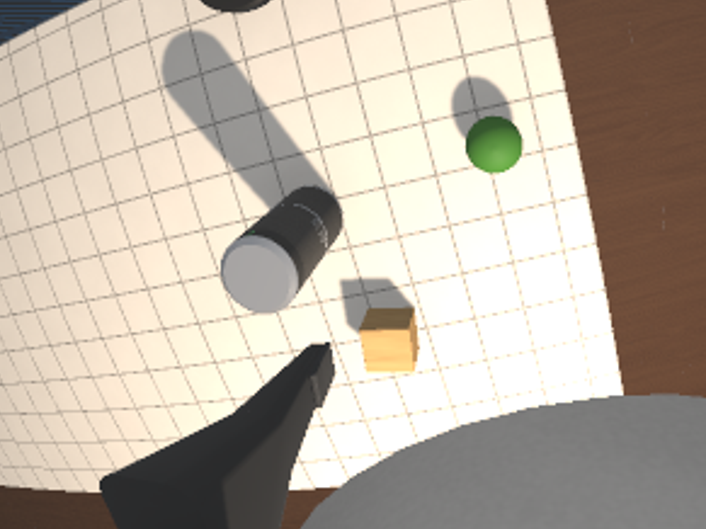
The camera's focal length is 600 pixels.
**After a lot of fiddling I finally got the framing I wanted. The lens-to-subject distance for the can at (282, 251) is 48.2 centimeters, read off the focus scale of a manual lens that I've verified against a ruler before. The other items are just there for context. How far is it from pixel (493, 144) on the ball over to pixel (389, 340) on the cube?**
Straight line: 23.3 centimeters.

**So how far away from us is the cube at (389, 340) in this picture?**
It's 62.7 centimeters away.

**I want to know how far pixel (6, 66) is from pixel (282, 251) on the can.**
It comes to 51.1 centimeters.

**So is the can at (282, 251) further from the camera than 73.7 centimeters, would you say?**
nope

